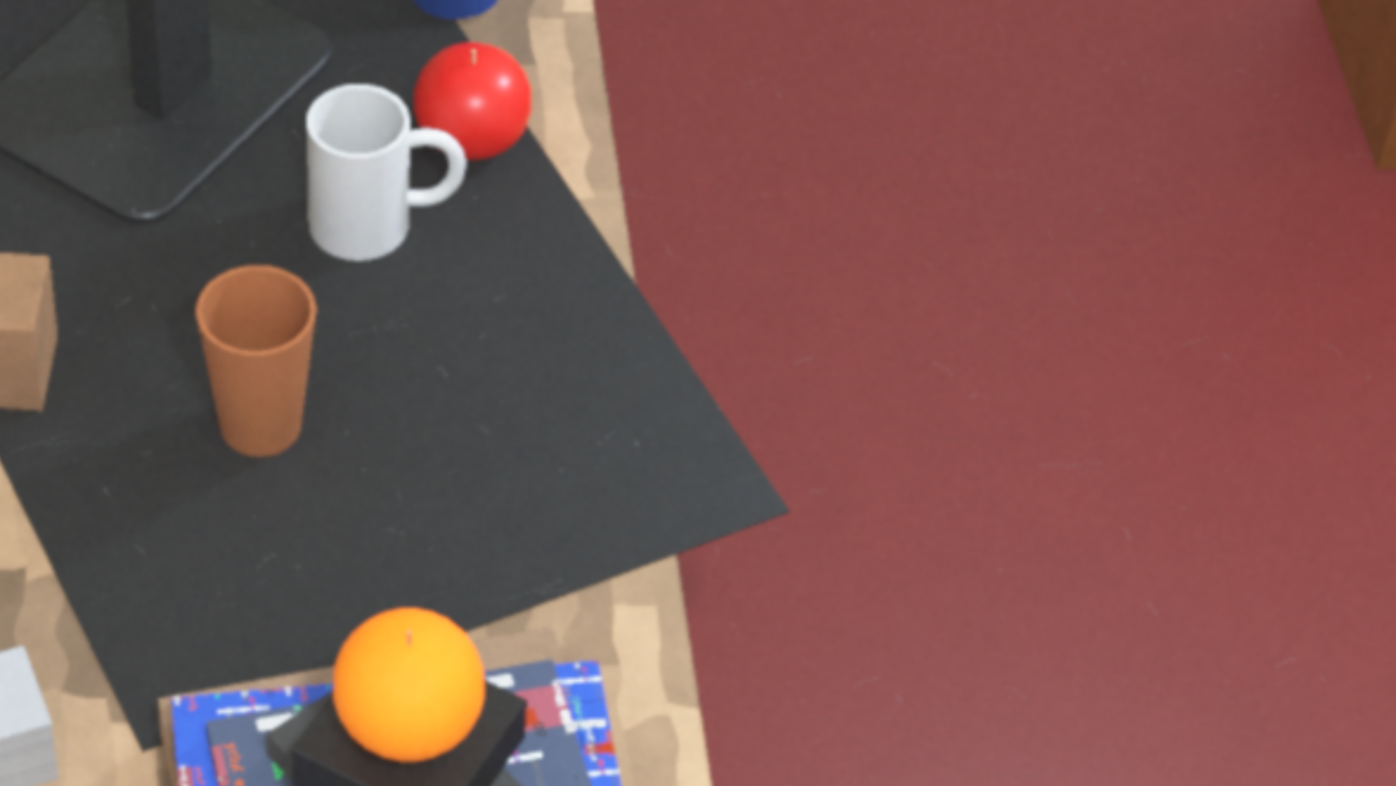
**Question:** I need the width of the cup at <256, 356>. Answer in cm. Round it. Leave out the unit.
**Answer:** 6

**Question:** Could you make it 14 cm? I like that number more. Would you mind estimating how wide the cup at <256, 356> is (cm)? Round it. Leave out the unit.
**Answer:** 6

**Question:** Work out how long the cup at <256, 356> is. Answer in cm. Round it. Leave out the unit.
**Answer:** 12

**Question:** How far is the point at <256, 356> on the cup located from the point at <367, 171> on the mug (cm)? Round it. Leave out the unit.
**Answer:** 19

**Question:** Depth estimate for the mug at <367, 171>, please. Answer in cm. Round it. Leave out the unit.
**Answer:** 218

